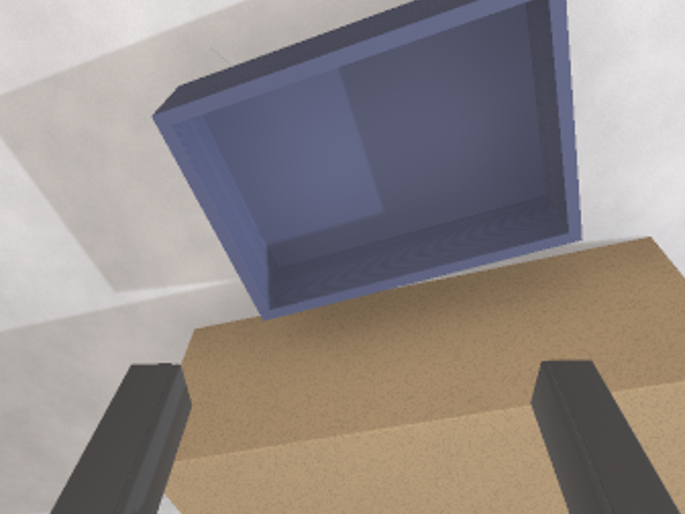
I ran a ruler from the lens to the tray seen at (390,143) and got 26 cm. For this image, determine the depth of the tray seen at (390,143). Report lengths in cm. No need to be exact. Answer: Depth: 26 cm.
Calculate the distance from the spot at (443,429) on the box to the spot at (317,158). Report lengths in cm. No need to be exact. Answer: It comes to 14 cm.
